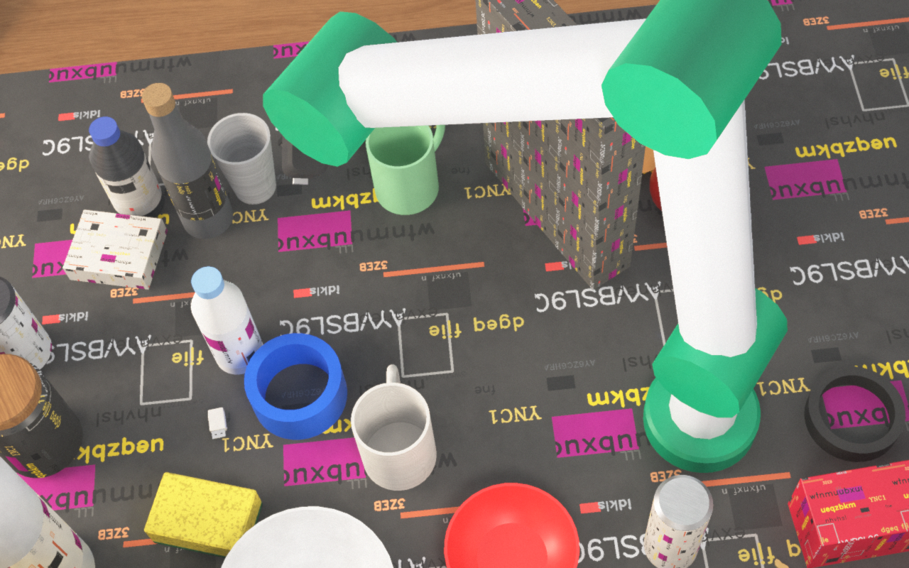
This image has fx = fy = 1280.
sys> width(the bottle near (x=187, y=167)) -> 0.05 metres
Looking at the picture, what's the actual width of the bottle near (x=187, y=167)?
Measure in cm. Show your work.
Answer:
True size = 5.0 cm (as stated)
No estimate is needed, so the answer is 5.0 cm.
